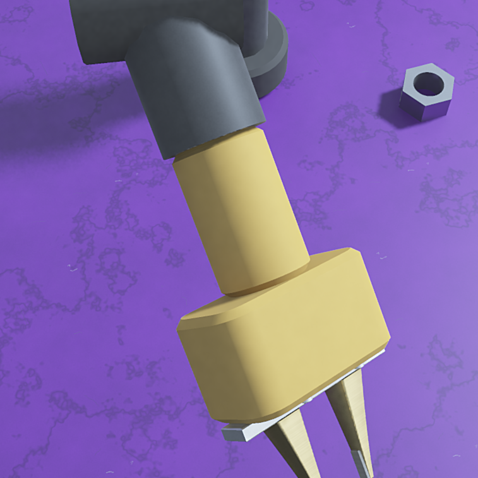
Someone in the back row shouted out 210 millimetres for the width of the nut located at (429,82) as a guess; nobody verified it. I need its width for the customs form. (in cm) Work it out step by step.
Depth ≈ 66.9 cm
Edge pixels: (401, 88), (451, 96)
Apparent size = √((451 - 401)² + (96 - 88)²) = 51 px
Focal length ≈ 850 px
Physical size = depth · apparent size / focal length = 66.9 · 51 / 850 = 4.0 cm
